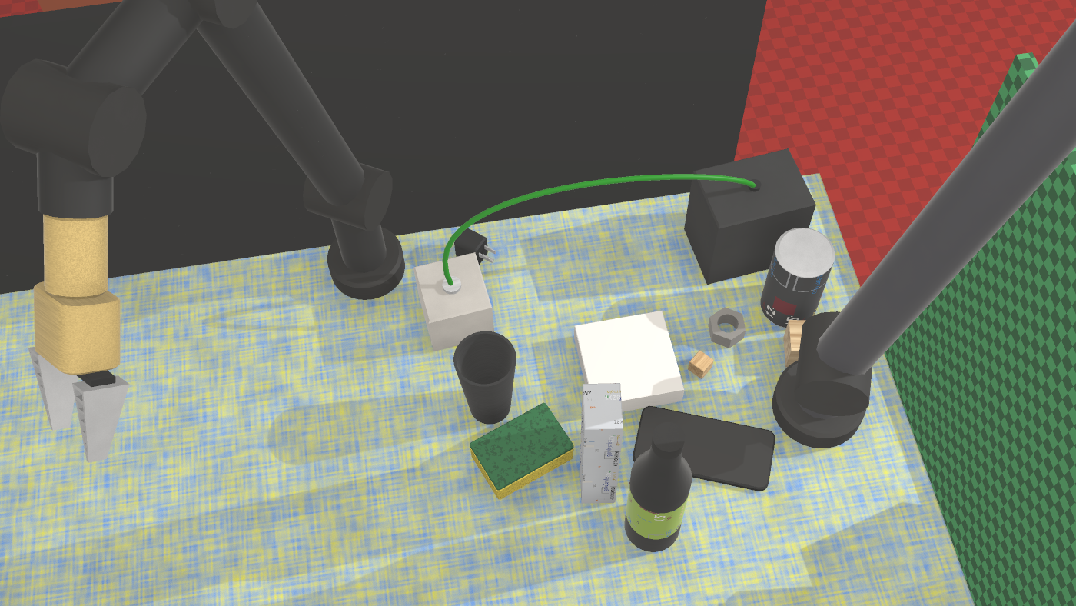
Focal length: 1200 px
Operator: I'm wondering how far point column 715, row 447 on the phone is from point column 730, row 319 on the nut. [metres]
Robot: Around 0.17 meters.
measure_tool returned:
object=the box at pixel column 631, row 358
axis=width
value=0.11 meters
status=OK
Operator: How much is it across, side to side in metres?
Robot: 0.11 meters
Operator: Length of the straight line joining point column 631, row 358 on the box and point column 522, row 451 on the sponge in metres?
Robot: Straight line: 0.17 meters.
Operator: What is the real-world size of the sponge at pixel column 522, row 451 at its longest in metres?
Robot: It's 0.1 meters long.
